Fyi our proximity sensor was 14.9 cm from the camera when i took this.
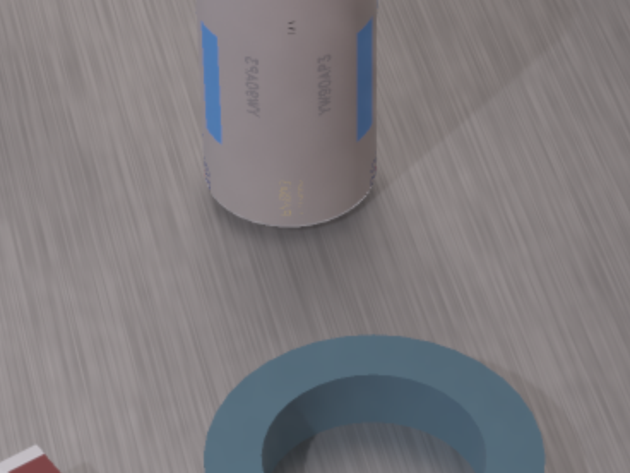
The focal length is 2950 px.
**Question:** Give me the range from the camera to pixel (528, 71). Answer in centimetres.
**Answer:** 118.2

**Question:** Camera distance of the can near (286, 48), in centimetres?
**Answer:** 105.2

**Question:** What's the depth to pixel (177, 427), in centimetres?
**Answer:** 104.1

